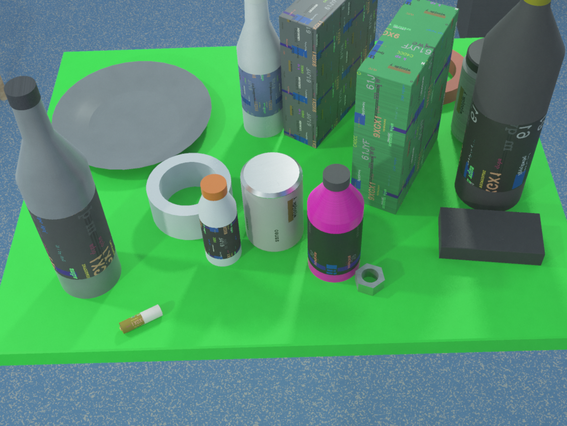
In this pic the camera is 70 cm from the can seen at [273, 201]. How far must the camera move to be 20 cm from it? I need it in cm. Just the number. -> 50
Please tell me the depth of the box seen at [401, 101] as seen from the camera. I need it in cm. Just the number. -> 67.5
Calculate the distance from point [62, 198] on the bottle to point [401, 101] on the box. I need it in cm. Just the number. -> 30.1
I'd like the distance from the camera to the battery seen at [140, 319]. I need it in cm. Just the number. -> 70.4
